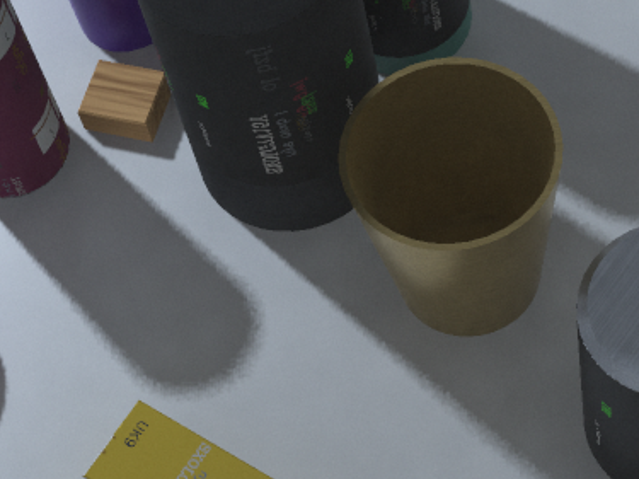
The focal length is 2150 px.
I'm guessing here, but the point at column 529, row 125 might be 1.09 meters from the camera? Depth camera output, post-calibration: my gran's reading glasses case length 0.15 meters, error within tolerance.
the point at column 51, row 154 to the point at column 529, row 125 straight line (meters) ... 0.23
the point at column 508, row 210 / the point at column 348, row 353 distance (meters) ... 0.09
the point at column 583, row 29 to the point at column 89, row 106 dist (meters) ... 0.23
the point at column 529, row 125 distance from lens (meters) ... 0.87
